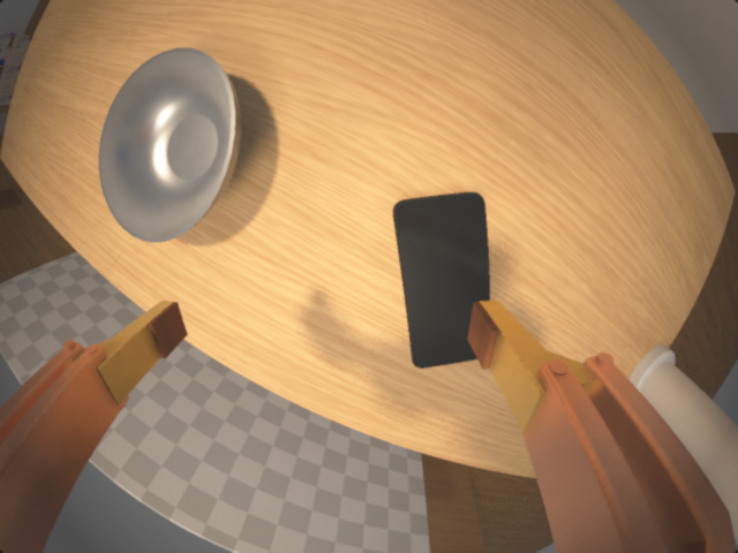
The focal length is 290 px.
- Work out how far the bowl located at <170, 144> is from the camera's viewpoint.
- 19 cm
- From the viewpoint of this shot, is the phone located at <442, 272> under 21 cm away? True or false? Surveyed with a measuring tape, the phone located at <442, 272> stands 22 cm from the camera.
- false
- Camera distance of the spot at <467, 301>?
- 23 cm
